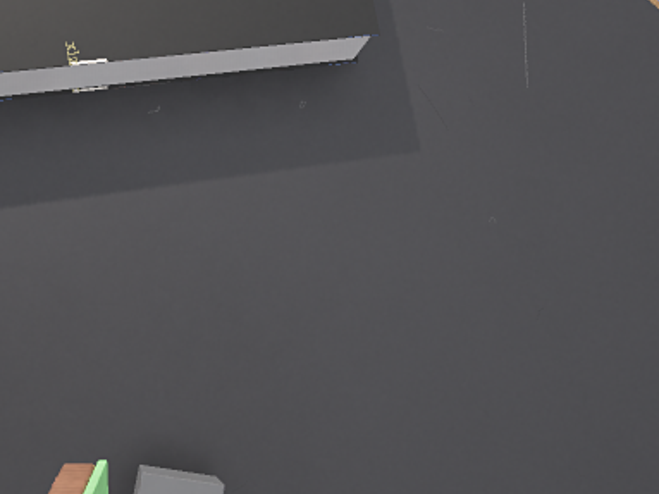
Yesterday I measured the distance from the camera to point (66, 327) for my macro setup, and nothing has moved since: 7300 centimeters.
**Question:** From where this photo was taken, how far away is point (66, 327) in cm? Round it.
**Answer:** 7300 centimeters can't be right. It looks like about 34 centimeters.

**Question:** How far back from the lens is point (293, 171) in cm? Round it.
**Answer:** Approximately 37 centimeters.

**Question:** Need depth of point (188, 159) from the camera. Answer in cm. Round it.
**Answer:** Approximately 36 centimeters.

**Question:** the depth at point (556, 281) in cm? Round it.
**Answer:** Approximately 39 centimeters.

